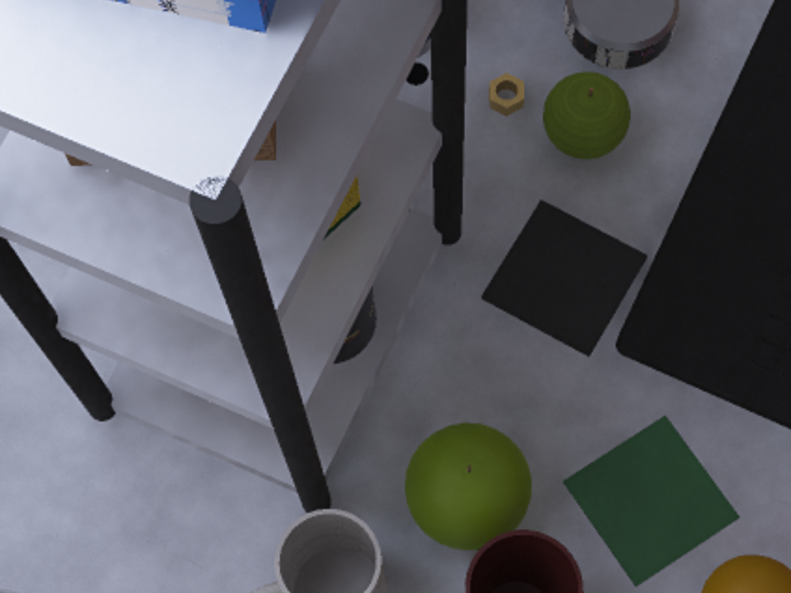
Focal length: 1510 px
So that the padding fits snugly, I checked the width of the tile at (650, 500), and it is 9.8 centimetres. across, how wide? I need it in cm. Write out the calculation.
Actual span = 9.8 cm, as given
There's nothing to calculate: the width is 9.8 cm.
